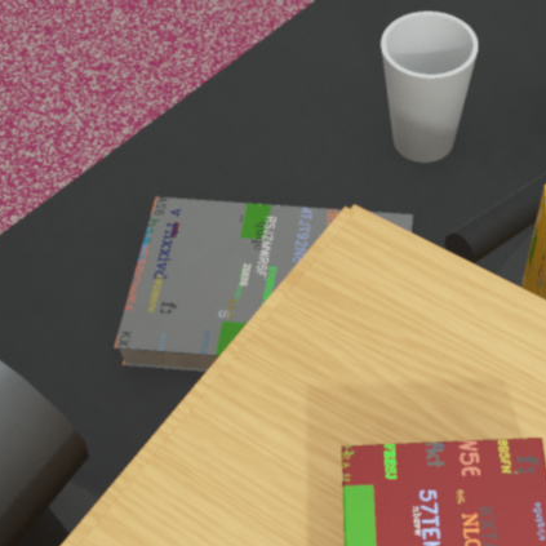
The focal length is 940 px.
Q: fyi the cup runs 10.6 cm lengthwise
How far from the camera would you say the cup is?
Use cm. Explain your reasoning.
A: Physical size = 10.6 cm (as stated)
Endpoints: (425, 12), (443, 156)
Size in the image = √((443 − 425)² + (156 − 12)²) = 145 px
Distance from the camera = focal length × physical size / size in the image = 940 × 10.6 / 145 = 68.7 cm
